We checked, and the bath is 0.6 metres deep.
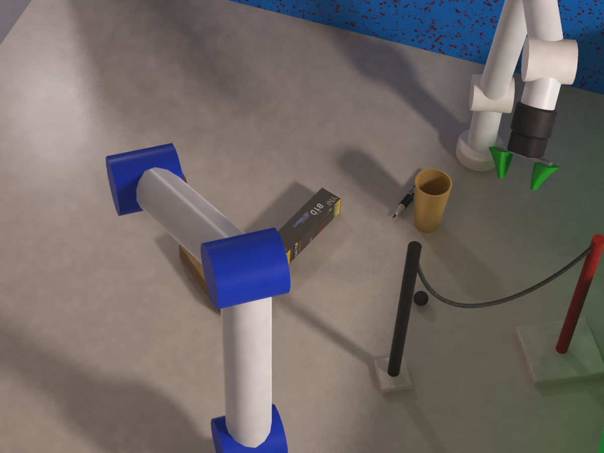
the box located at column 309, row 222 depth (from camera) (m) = 2.4
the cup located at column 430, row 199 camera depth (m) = 2.3
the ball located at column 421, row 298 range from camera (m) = 2.3
